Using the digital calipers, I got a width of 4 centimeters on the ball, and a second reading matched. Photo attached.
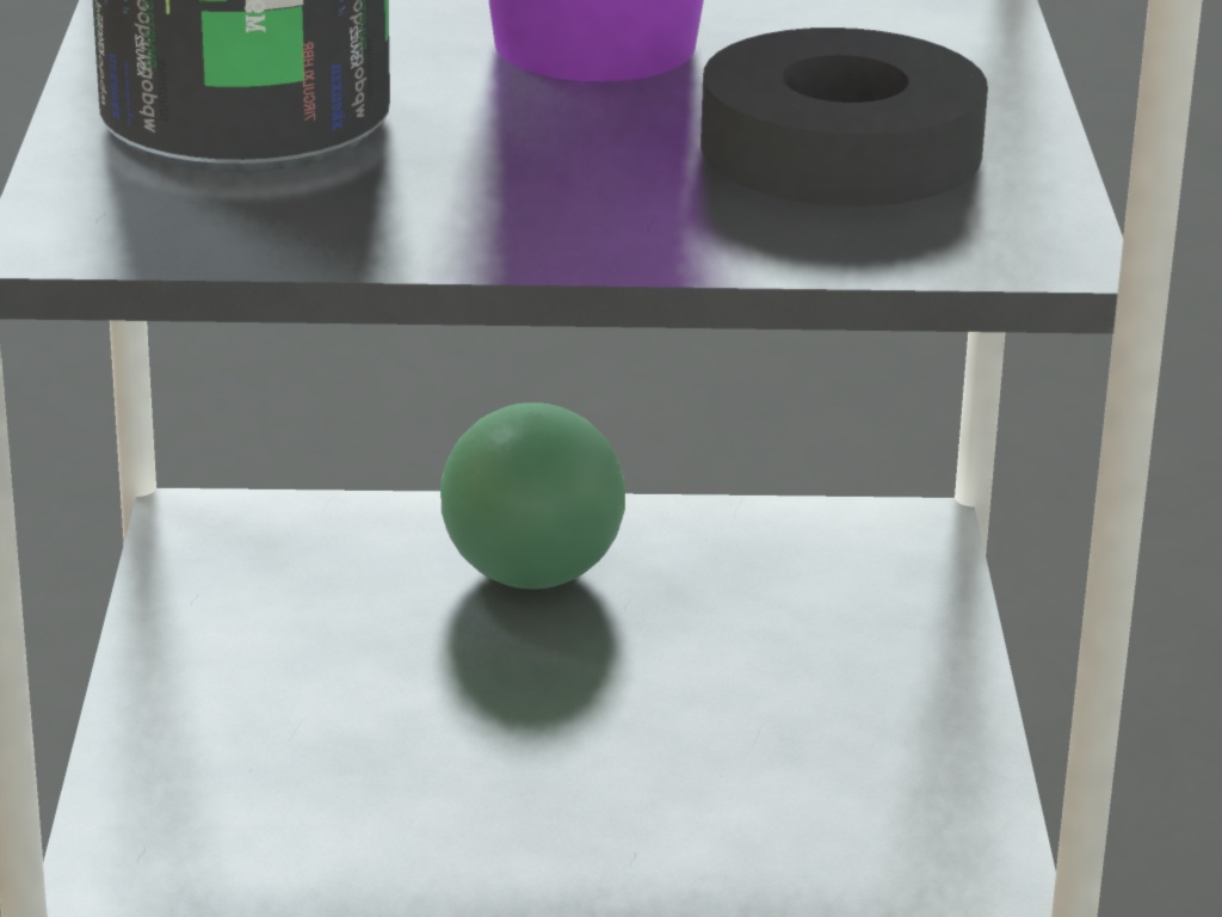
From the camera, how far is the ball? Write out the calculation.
True size = 4.0 cm (from the question)
Opposite edges: (440, 495), (624, 495)
Apparent size = 624 - 440 = 184 px
Focal length ≈ 3150 px
Distance = focal length * true size / apparent size = 3150 * 4.0 / 184 = 68.5 cm
